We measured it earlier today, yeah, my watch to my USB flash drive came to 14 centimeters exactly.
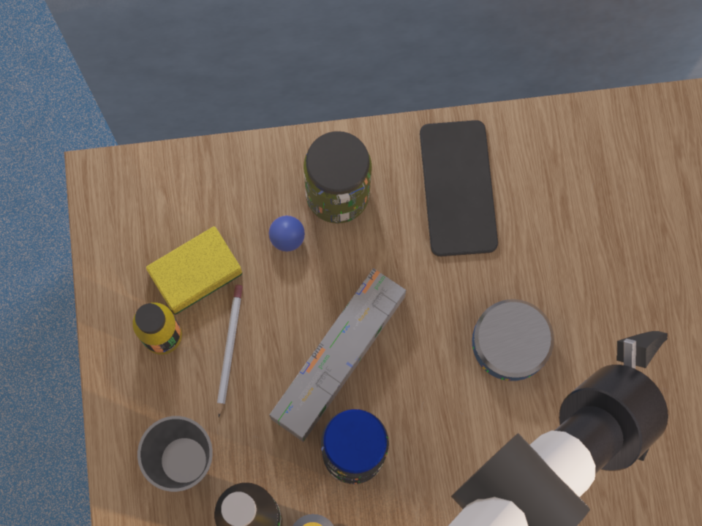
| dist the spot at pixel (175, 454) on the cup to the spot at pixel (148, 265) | 20.7 centimeters |
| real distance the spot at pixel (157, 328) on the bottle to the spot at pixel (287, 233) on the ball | 18.4 centimeters |
